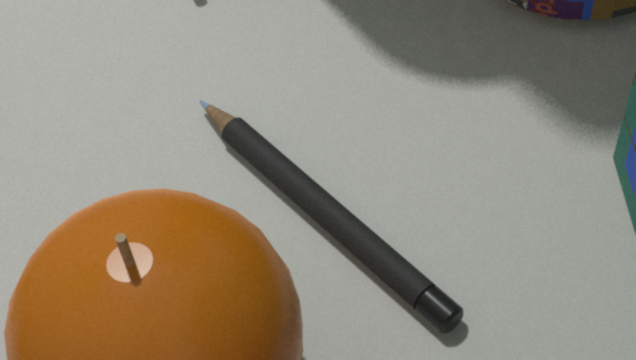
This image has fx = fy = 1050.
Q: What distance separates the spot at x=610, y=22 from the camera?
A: Roughly 376 mm
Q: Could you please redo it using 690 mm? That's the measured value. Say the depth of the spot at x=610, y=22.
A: 690 mm
